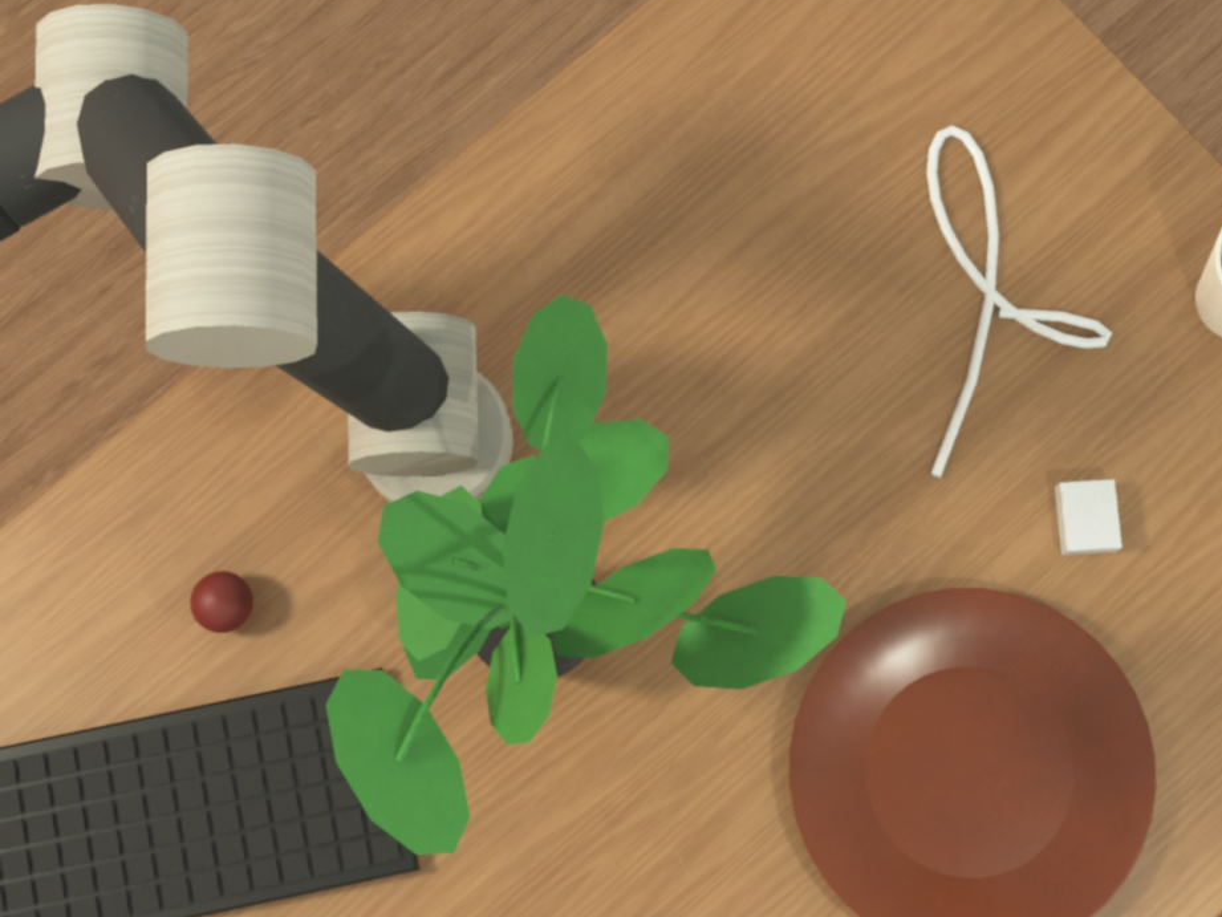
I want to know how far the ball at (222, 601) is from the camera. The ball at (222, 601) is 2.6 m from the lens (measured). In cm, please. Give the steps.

Depth = 260.0 cm (given)
So the depth is 260.0 cm.
